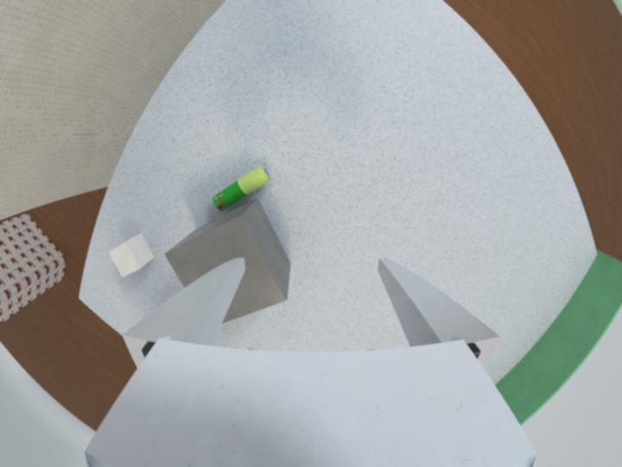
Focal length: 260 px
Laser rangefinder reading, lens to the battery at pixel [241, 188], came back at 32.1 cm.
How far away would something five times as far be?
160.5 cm
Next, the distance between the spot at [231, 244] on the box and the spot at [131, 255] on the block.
19.4 cm
